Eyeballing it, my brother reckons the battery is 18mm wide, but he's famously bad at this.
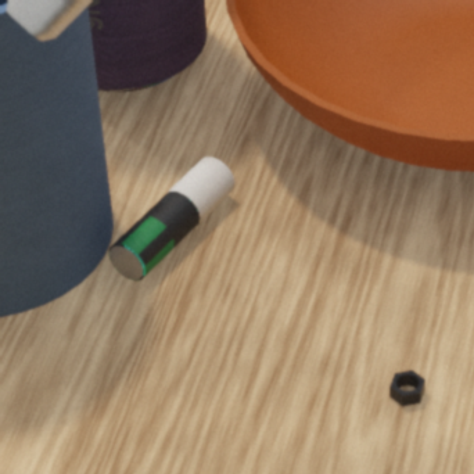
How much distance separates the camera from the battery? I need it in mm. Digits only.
640
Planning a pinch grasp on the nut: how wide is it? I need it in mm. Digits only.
10
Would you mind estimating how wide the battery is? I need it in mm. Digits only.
14
